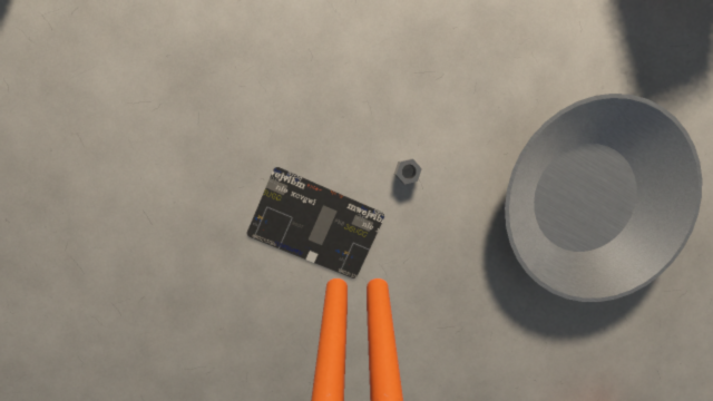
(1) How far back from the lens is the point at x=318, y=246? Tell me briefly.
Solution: 24 cm from the camera.
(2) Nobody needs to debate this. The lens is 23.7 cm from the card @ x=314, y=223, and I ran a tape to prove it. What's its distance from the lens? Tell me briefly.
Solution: 23.7 cm from the camera.
